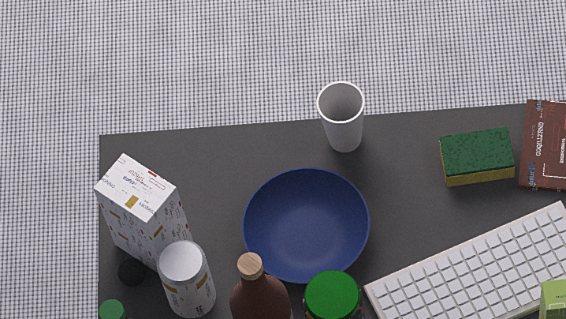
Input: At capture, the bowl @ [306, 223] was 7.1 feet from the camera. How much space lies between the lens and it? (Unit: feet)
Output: 7.1 feet
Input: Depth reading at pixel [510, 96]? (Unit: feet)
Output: Around 9.3 feet
